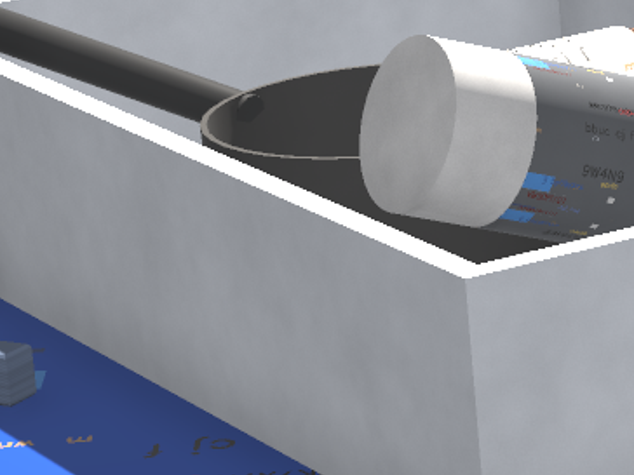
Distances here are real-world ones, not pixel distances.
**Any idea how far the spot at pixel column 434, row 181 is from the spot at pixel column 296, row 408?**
roughly 0.12 m

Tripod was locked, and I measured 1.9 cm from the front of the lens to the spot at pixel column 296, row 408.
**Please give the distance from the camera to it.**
1.9 cm can't be right. It looks like about 1.89 m.

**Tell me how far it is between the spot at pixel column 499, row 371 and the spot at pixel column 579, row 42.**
roughly 0.55 m

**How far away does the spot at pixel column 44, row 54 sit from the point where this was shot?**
roughly 2.18 m

